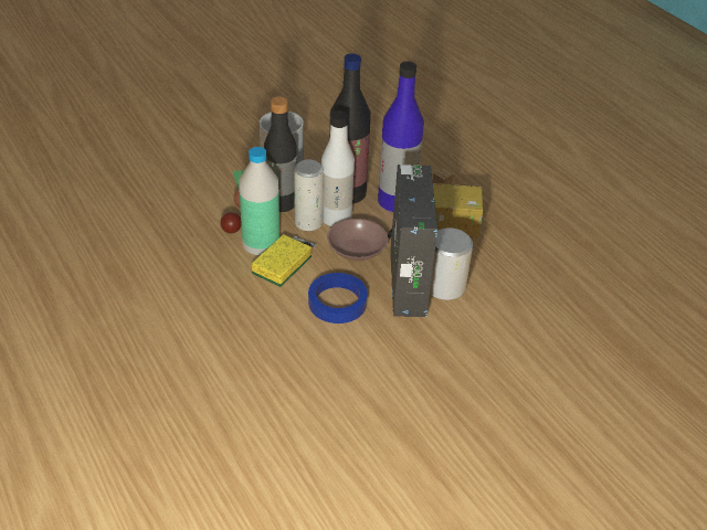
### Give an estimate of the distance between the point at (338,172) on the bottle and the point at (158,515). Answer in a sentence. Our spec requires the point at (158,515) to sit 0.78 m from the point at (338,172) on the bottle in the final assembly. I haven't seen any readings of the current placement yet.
A straight line from the point at (338,172) on the bottle to the point at (158,515) would be 0.69 m long.

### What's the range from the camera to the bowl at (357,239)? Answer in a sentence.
In camera coordinates, the bowl at (357,239) has a depth of 1.75 m.

